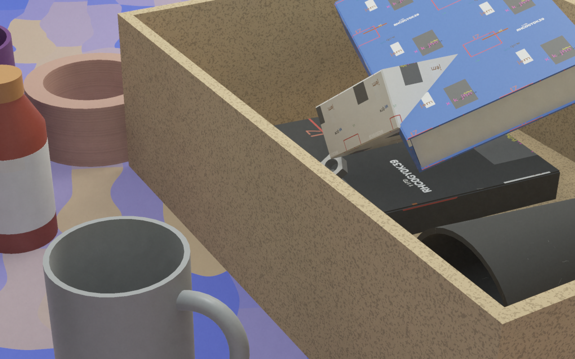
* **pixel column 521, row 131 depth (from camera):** 81.6 cm
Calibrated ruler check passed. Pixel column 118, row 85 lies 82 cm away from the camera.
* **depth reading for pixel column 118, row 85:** 82 cm
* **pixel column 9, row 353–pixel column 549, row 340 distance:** 30.2 cm
